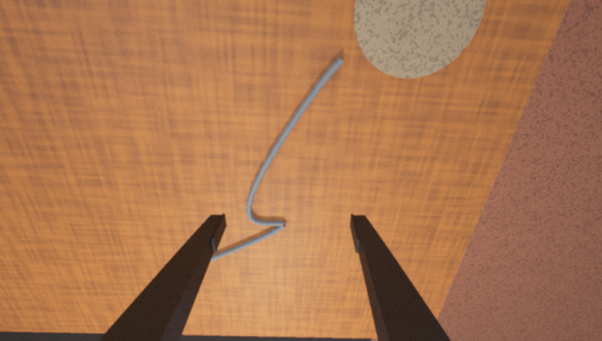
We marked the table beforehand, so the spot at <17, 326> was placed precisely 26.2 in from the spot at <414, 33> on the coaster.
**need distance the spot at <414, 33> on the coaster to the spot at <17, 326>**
26.2 in

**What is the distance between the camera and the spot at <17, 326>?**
16.7 in

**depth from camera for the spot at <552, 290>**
57.8 in

